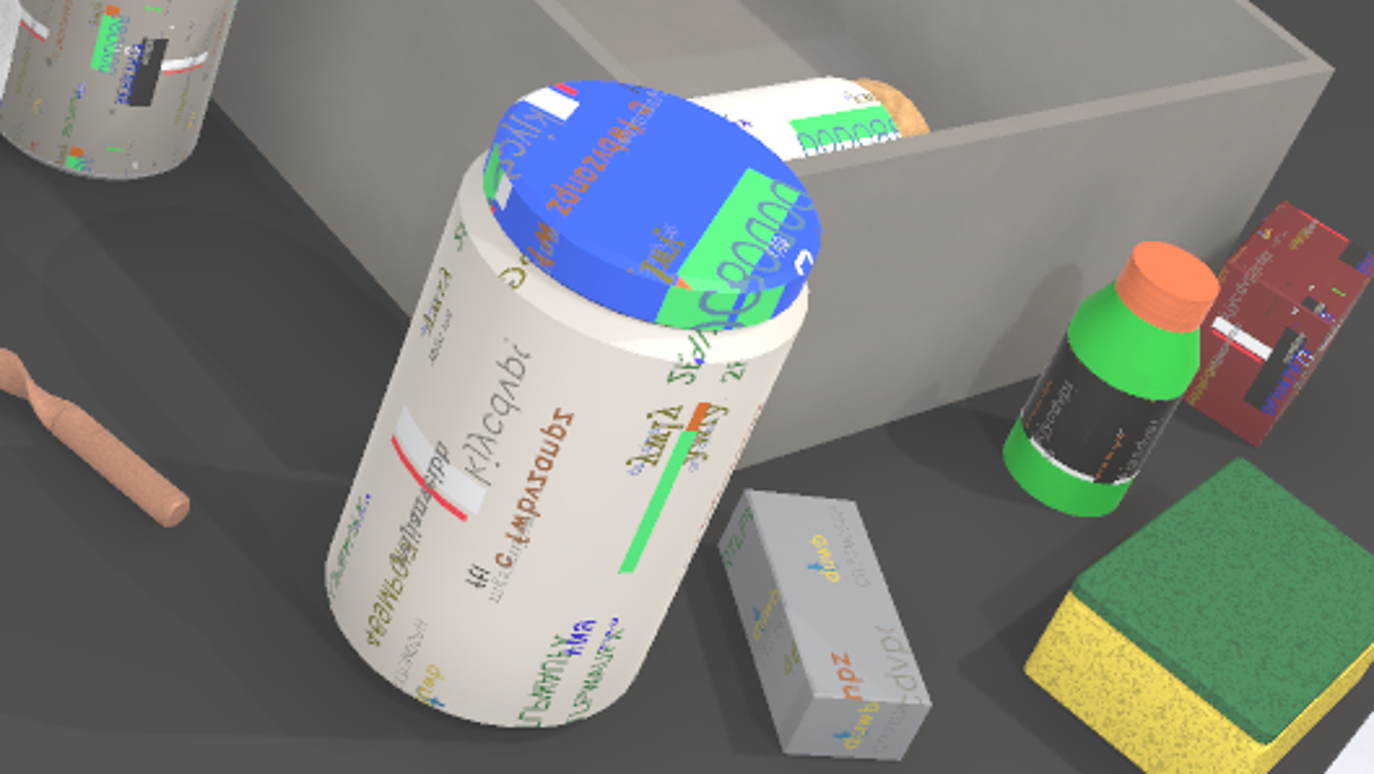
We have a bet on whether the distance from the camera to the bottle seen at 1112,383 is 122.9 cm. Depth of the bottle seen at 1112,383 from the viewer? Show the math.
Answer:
Physical size ≈ 4.2 cm
Endpoints: (1057, 345), (1173, 410)
Size in the image = √((1173 − 1057)² + (410 − 345)²) = 133 px
Focal length ≈ 2480 px
Depth = focal length × physical size / size in the image = 2480 × 4.2 / 133 = 78.3 cm
